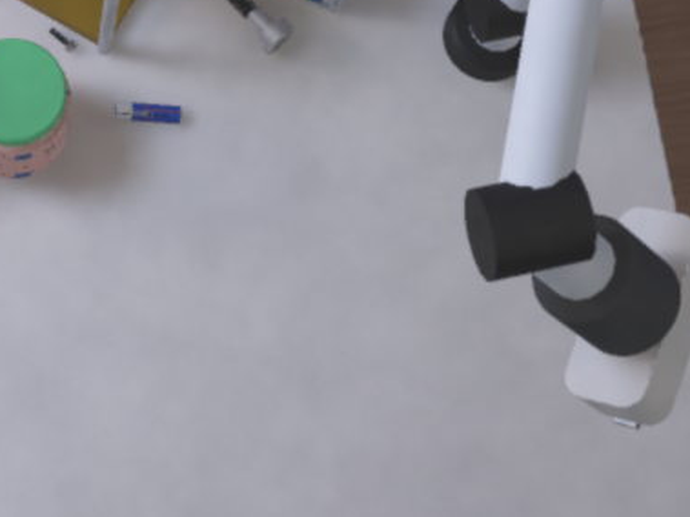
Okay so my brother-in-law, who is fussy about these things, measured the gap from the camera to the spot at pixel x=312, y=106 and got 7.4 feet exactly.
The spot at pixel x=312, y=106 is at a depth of 7.4 feet.
